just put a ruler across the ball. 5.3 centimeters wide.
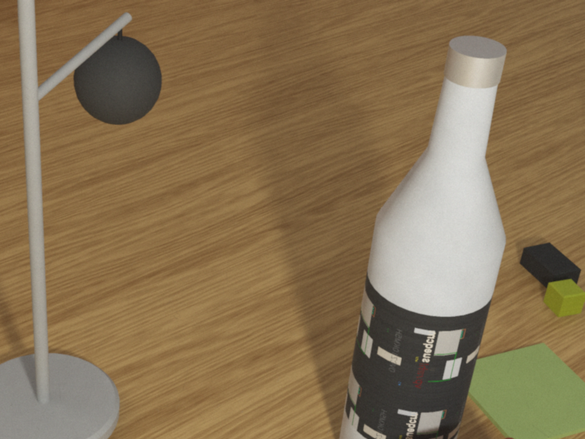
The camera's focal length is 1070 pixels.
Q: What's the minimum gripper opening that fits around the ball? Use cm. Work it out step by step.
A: True span ≈ 5.3 cm (given)
There's nothing to calculate: the width is 5.3 cm.
